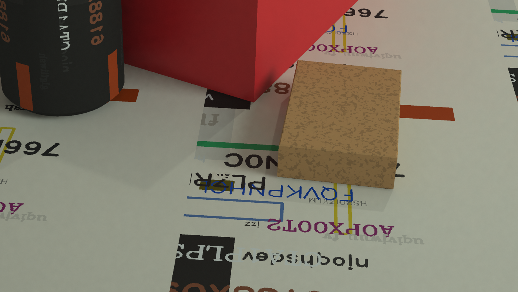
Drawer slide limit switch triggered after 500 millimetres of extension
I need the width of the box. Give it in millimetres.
Around 75 millimetres.

